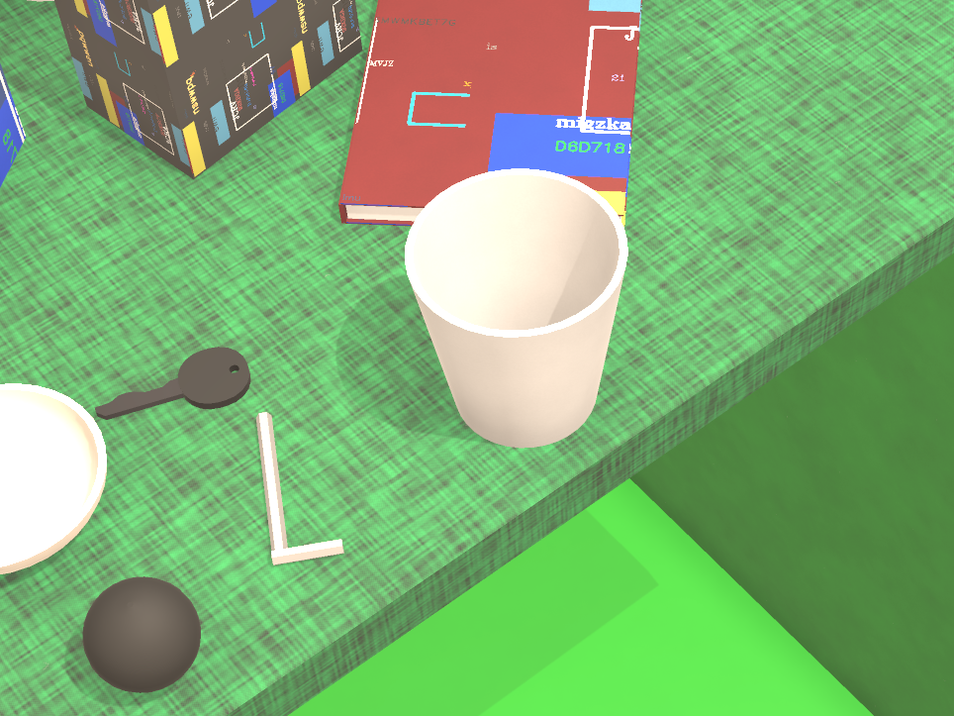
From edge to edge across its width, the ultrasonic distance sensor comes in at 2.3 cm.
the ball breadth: 4 cm
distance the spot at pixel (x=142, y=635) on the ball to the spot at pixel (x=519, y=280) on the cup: 20 cm
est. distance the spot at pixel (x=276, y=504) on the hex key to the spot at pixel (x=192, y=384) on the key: 7 cm
